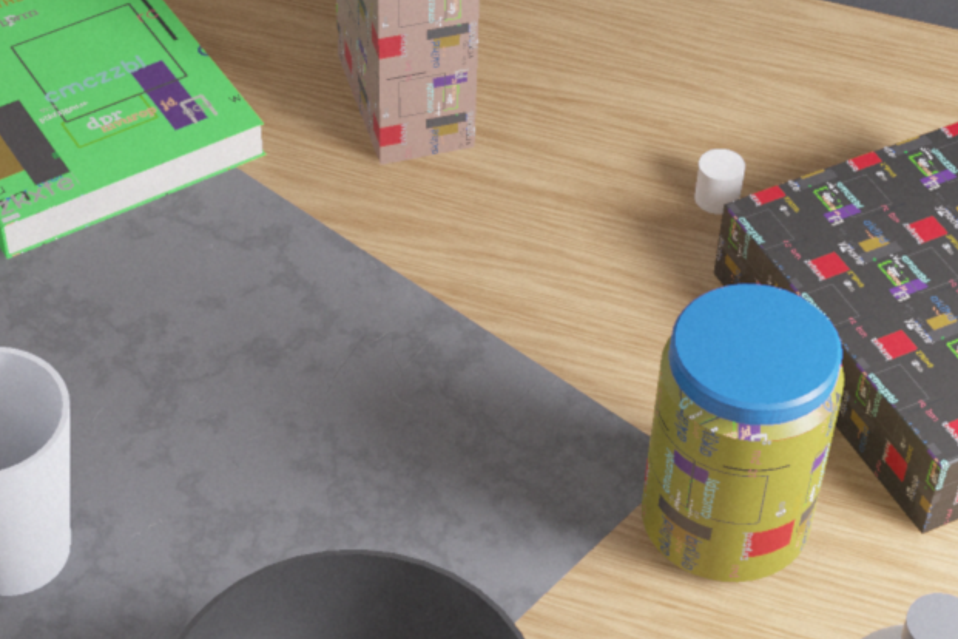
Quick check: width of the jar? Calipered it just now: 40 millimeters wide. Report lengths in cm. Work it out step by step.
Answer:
Real size = 4.0 cm (given)
So the width is 4.0 cm.
